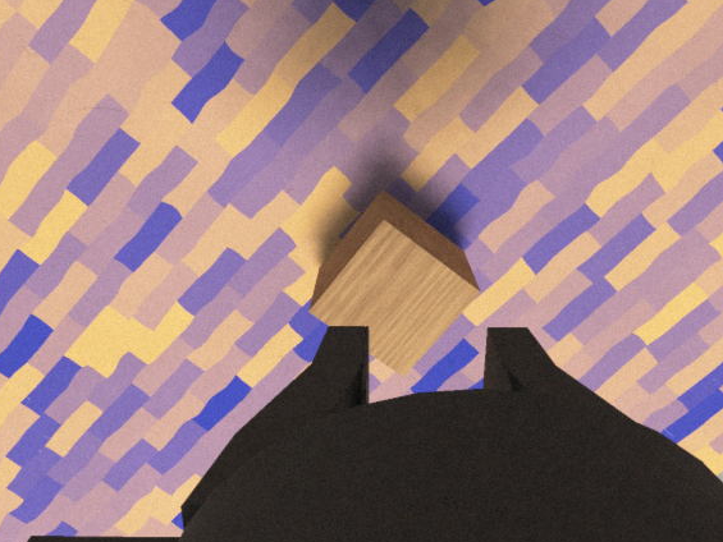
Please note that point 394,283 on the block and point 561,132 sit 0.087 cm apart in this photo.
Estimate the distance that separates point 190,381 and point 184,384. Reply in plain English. About 0.003 m.
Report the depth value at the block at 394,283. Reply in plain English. Roughly 0.205 m from the viewpoint.
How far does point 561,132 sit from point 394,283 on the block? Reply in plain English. About 0.087 m, going by the photo. Is 0.087 cm a typo?
